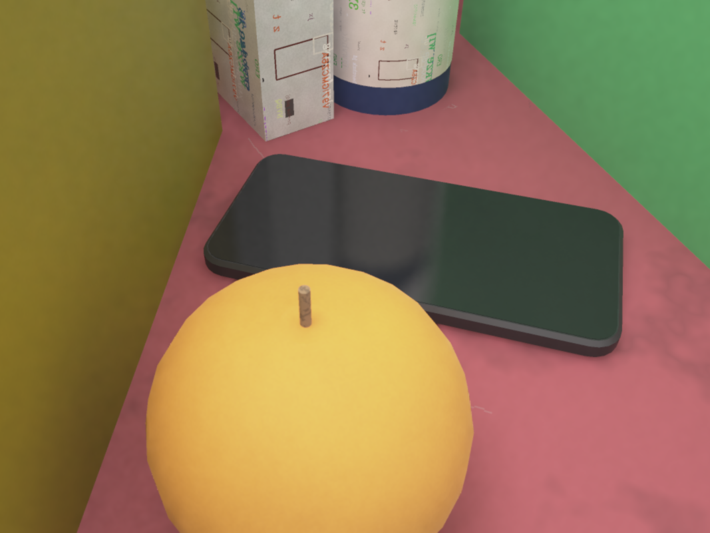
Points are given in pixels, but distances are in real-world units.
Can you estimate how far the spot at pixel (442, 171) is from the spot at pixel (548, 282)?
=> 82 mm
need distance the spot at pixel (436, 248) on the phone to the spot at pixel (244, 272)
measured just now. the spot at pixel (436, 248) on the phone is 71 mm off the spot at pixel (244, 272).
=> 71 mm
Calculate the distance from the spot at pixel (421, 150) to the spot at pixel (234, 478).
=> 214 mm
